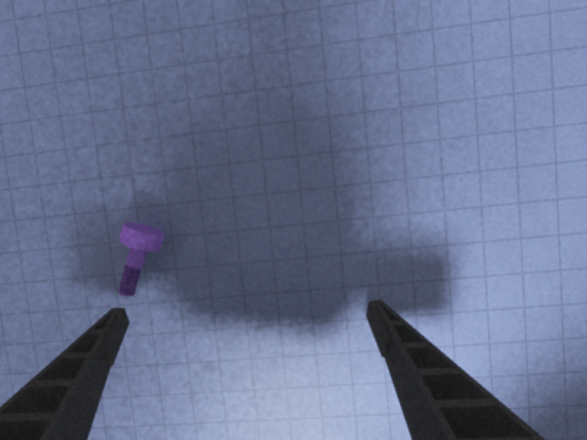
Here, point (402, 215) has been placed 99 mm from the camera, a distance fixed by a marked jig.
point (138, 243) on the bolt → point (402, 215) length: 76 mm.
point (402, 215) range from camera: 99 mm.
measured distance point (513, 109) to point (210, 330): 108 mm.
